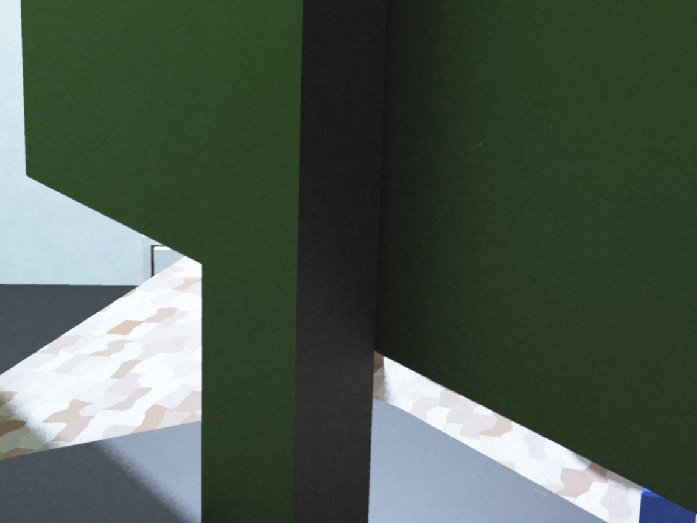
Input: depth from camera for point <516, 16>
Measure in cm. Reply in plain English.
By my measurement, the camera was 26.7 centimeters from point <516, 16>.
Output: The camera is 26.7 centimeters from point <516, 16>.
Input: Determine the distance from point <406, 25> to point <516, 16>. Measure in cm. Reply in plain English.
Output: It comes to 3.8 centimeters.
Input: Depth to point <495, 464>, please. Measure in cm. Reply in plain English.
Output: Depth: 41 centimeters.
